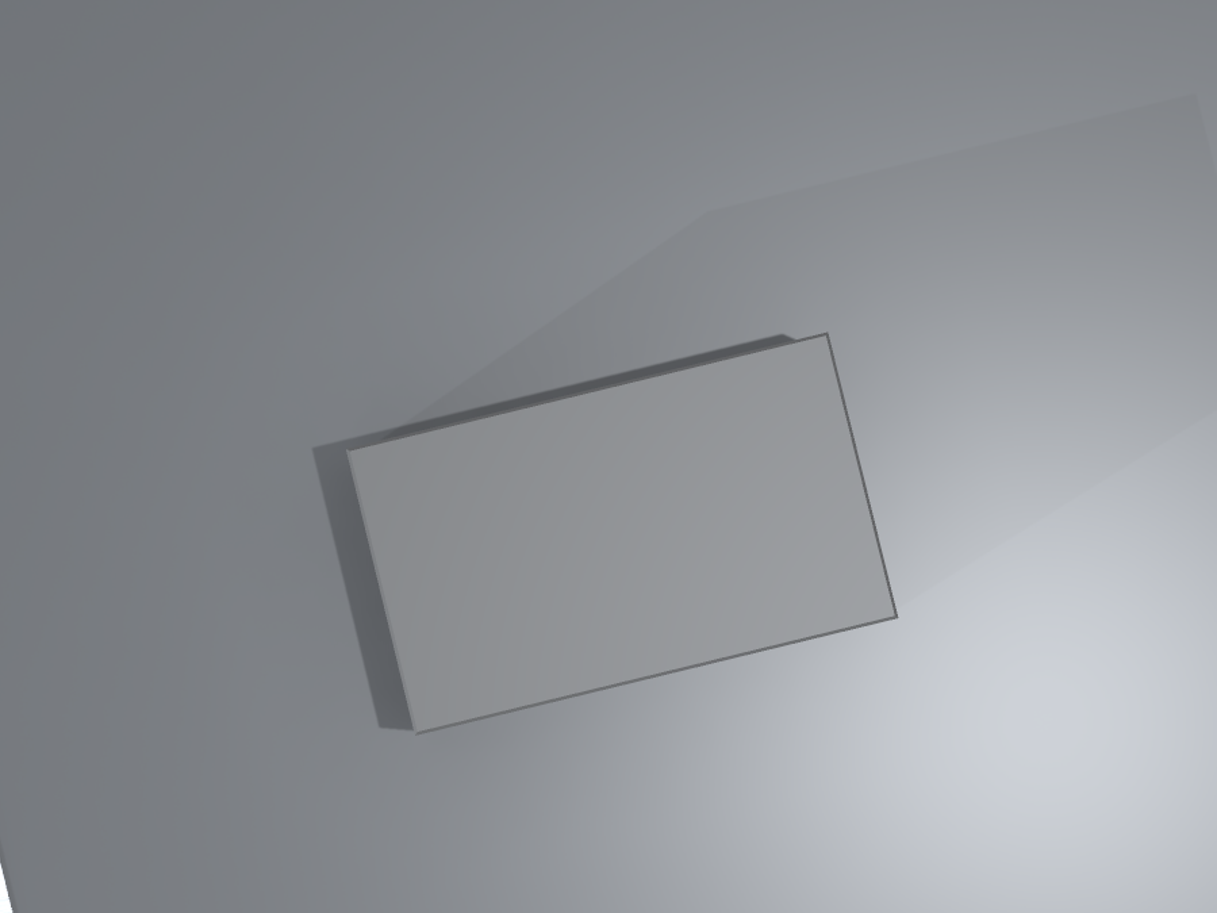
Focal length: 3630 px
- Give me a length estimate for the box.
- 0.119 meters, roughly.
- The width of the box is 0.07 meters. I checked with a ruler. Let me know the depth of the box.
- The camera is 0.865 meters from the box.
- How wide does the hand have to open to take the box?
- 0.07 meters
